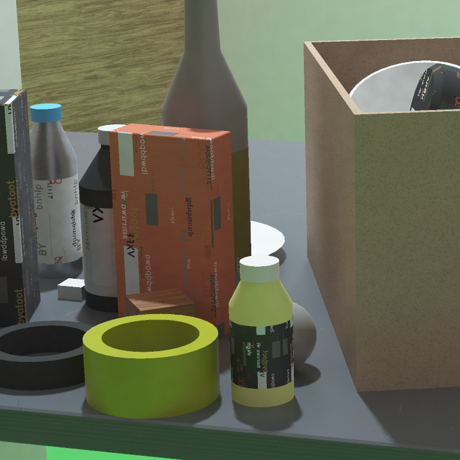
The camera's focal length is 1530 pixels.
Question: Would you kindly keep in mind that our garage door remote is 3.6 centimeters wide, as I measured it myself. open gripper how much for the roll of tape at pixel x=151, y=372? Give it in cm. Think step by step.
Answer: Depth ≈ 117.1 cm
Endpoints: (84, 369), (219, 363)
Size in the image = √((219 - 84)² + (369 - 363)²) = 135 px
Actual size = depth × size in the image / focal length = 117.1 × 135 / 1530 = 10.3 cm
